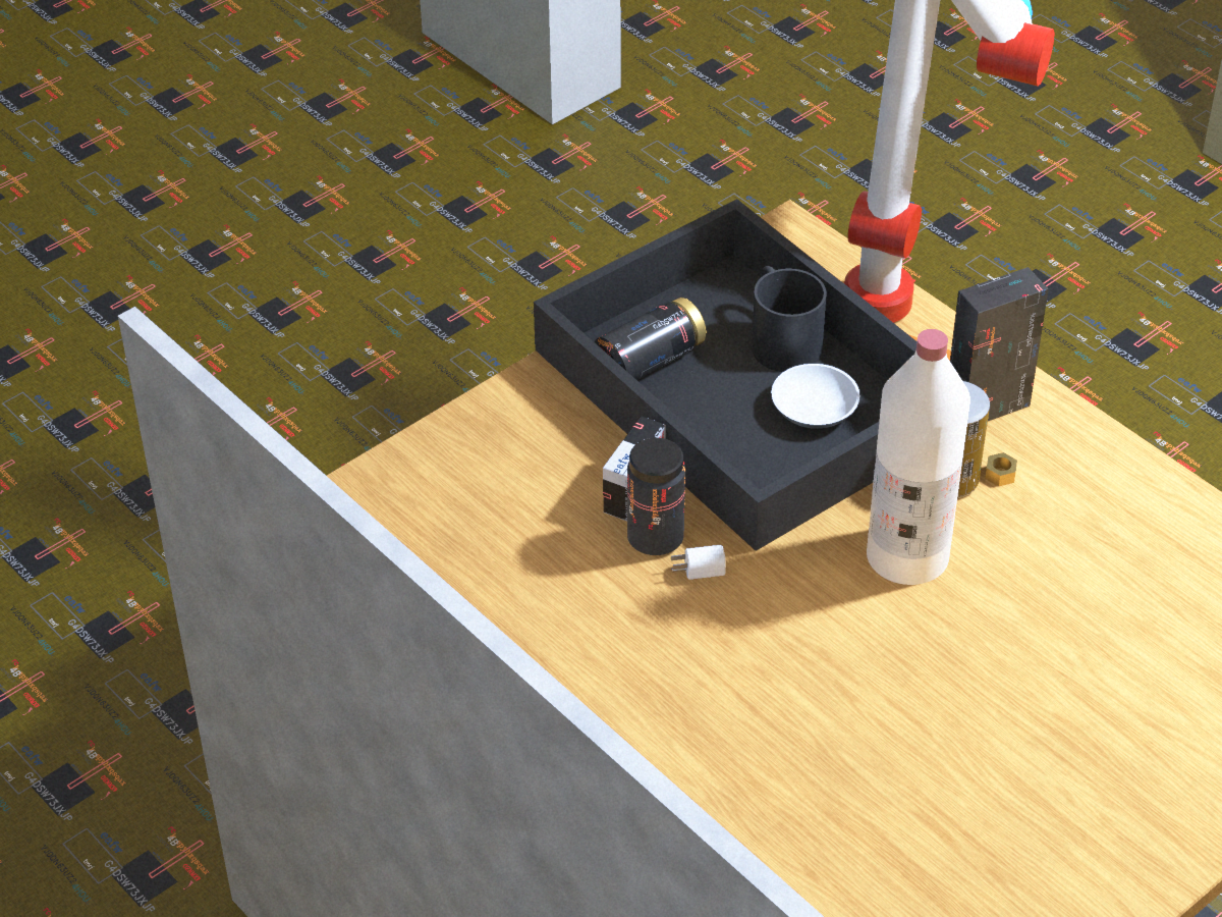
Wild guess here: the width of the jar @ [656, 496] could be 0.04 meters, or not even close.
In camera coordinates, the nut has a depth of 2.76 meters.
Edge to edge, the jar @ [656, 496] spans 0.06 meters.
